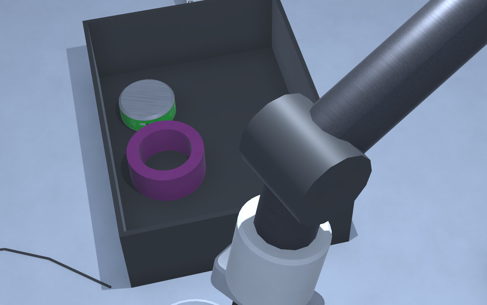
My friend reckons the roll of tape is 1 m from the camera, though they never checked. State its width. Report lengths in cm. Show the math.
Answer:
Depth ≈ 118.3 cm
Edges: (128, 166), (204, 155)
Span in pixels = √((204 − 128)² + (166 − 155)²) = 77 px
Focal length ≈ 840 px
Physical span = depth × span in pixels ÷ focal length = 118.3 × 77 ÷ 840 = 10.8 cm
